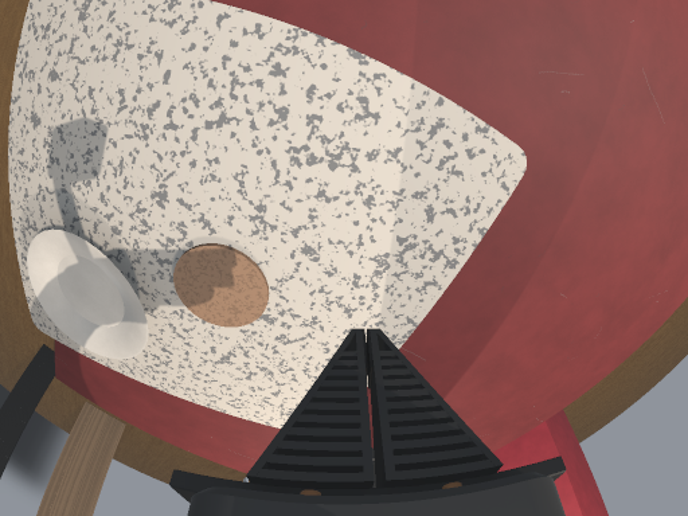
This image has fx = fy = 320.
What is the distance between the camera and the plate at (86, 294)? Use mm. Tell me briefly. The plate at (86, 294) sits 263 mm from the camera.
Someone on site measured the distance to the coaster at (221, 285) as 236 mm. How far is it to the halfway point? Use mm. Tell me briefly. That comes to 118 mm.
